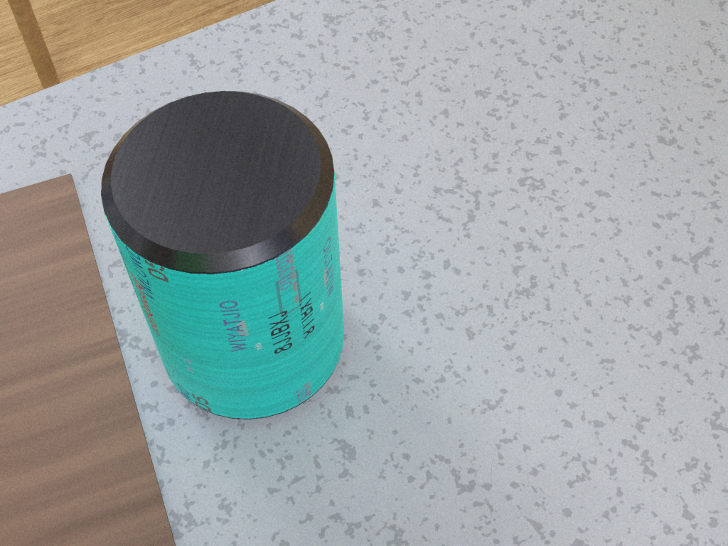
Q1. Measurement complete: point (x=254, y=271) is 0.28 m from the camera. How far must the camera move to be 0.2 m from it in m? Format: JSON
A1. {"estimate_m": 0.08}

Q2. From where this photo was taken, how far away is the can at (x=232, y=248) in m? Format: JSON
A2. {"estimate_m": 0.276}

